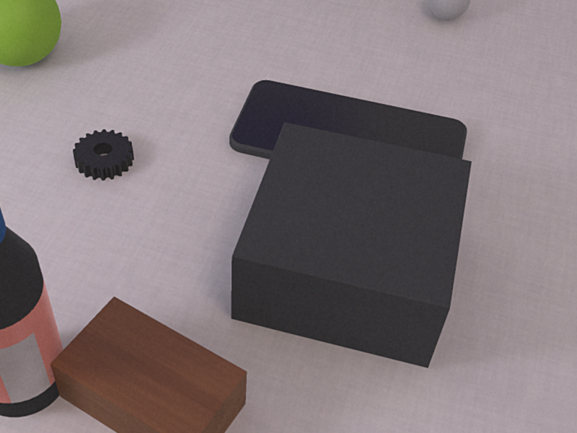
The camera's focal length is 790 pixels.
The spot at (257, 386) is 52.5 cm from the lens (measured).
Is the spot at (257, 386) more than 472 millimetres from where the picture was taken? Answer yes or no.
Yes.

